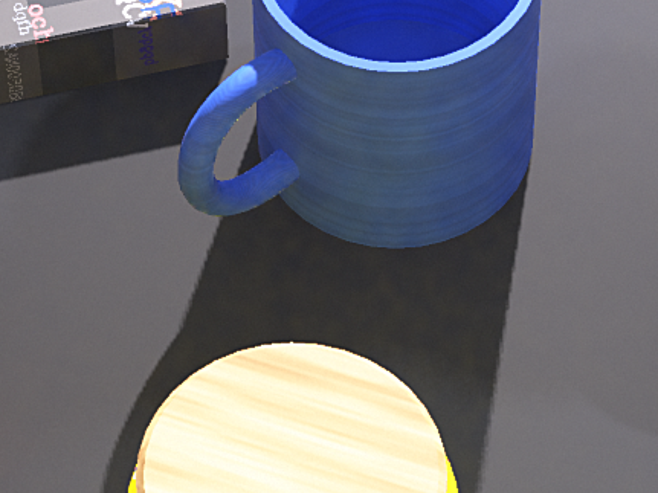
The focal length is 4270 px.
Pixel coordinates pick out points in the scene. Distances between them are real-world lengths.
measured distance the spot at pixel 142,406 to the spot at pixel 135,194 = 7 centimeters
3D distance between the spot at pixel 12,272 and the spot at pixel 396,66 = 14 centimeters
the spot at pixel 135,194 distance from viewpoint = 122 centimeters
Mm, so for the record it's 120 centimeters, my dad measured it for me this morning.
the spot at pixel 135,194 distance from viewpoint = 120 centimeters
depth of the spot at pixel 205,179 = 114 centimeters
